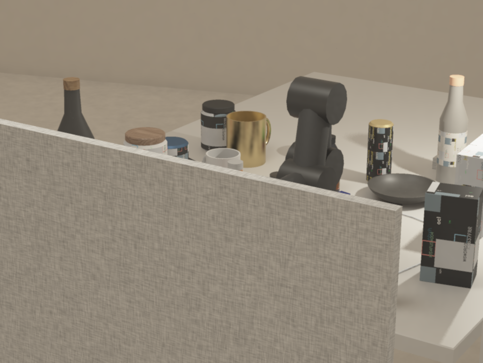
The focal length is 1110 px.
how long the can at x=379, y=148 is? 0.12 meters
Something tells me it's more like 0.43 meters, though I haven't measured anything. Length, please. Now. 0.12 meters
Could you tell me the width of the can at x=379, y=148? 0.05 meters
